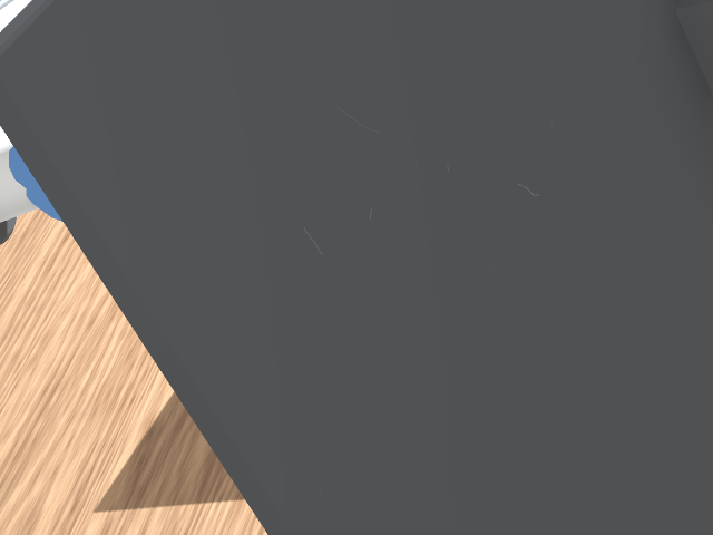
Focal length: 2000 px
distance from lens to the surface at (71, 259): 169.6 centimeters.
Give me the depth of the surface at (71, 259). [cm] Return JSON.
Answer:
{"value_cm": 169.6}
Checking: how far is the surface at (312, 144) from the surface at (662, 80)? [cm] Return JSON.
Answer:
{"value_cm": 21.5}
